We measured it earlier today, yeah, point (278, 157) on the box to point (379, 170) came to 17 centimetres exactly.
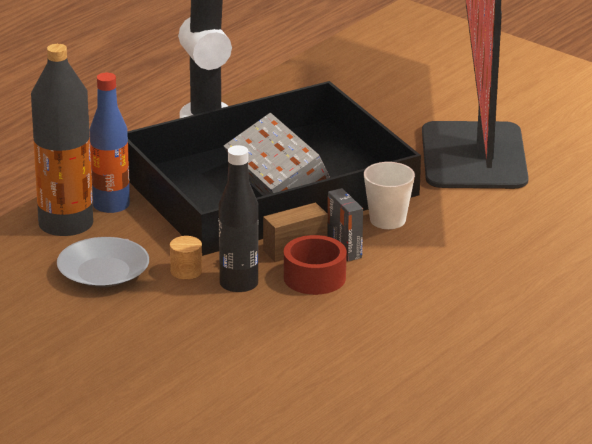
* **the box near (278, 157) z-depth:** 381 centimetres
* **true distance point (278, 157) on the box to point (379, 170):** 17 centimetres
